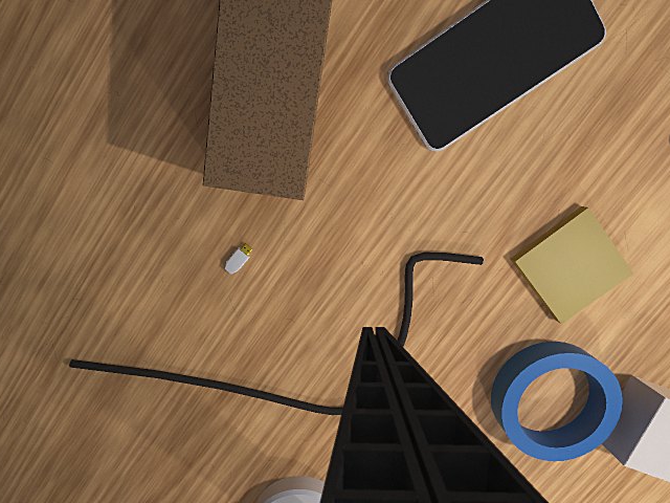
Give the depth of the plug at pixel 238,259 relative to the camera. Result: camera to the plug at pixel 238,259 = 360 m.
About 363 millimeters, going by the photo. Is 360 m a typo?
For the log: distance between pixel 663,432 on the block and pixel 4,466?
around 589 millimeters
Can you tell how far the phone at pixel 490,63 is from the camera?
around 339 millimeters
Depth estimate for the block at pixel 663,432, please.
around 378 millimeters
